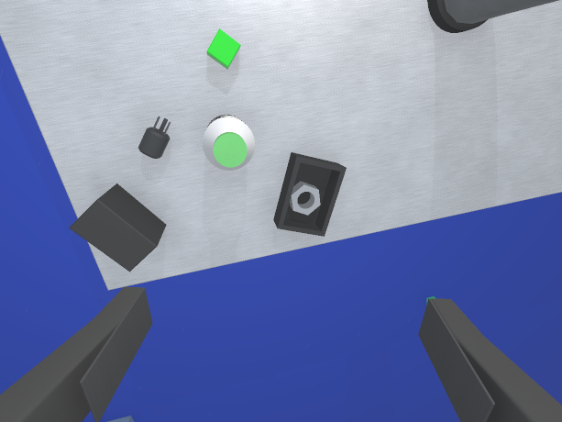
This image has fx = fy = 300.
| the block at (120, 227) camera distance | 33 cm |
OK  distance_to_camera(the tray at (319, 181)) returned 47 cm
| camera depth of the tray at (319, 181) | 47 cm |
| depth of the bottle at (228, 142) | 29 cm |
